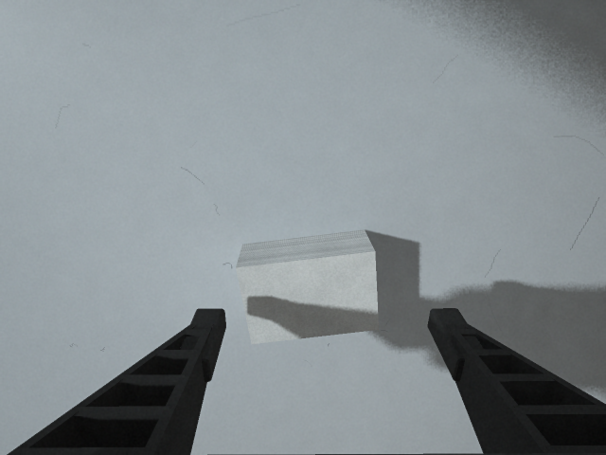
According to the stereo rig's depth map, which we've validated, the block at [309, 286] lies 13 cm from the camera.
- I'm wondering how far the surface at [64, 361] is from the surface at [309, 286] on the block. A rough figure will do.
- 12 cm.
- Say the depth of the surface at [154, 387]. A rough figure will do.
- 8 cm.
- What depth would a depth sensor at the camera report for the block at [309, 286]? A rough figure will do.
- 13 cm.
